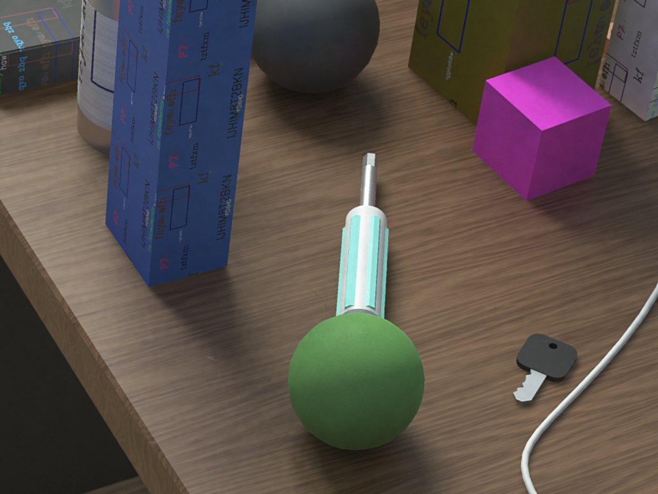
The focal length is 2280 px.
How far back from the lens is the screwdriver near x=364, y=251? The camera is 102.3cm from the screwdriver near x=364, y=251.
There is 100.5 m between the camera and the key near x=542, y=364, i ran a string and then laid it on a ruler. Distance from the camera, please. 100.5 m can't be right. It looks like about 100.5cm.
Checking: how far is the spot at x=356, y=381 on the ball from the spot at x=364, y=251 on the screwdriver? Just about 11.7cm.
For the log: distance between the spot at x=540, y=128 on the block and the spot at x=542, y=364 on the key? 12.4cm or so.
